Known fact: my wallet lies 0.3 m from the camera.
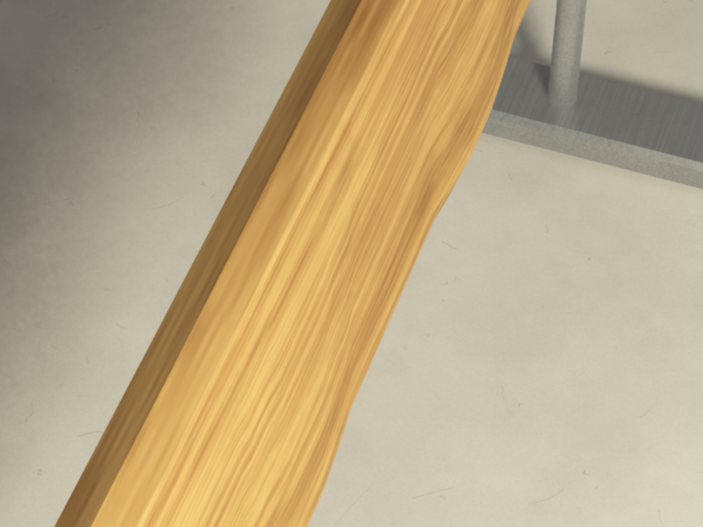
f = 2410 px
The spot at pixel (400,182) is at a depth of 0.548 m.
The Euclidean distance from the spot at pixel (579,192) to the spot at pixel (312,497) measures 0.287 m.
